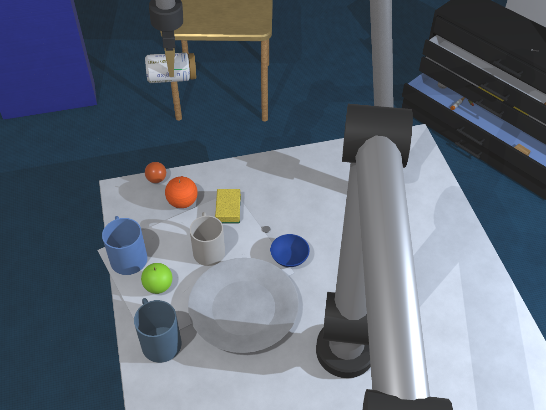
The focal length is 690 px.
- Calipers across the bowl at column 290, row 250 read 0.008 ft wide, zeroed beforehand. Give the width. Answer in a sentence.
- I think there's been a mix-up: it looks like 0.3 ft, not 0.008 ft.
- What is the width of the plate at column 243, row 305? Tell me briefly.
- 0.8 ft, roughly.
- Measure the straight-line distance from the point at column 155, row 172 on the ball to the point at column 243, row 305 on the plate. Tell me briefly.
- 1.5 ft
